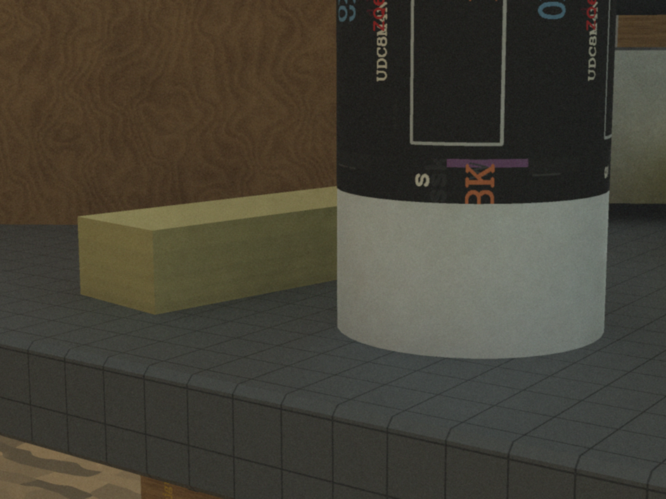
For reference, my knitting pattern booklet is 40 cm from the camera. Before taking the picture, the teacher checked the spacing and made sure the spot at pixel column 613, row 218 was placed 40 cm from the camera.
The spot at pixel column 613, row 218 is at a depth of 40 cm.
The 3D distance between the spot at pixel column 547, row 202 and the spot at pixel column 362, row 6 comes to 5 cm.
